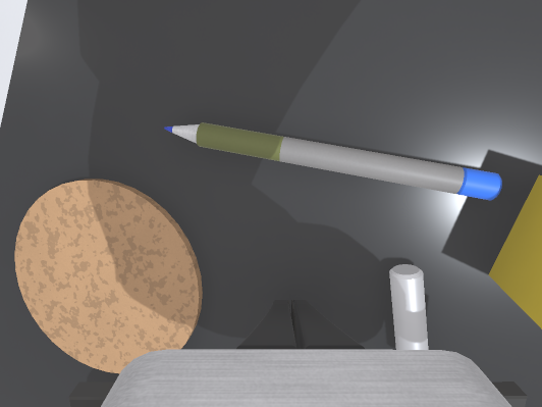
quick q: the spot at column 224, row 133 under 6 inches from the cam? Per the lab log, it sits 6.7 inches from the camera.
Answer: No
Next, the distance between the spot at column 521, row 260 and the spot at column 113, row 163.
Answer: About 8.8 inches
